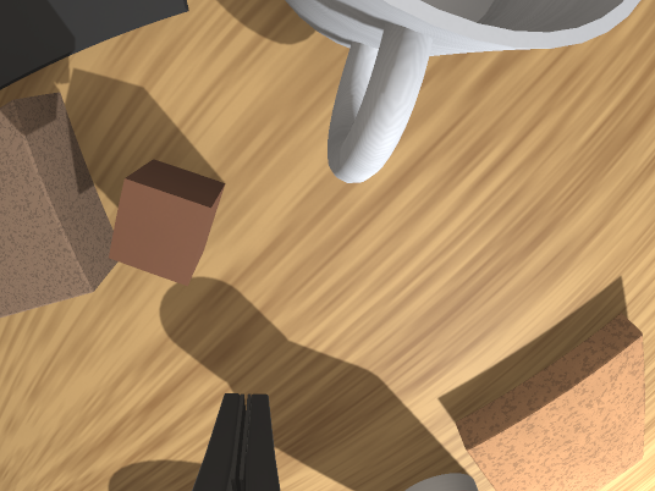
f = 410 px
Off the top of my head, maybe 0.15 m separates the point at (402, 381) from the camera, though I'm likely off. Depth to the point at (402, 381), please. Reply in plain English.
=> Its depth is about 0.192 m.
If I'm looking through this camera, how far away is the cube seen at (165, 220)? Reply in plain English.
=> I'd say 0.12 m.
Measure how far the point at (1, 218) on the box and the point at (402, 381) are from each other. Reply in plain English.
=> roughly 0.187 m
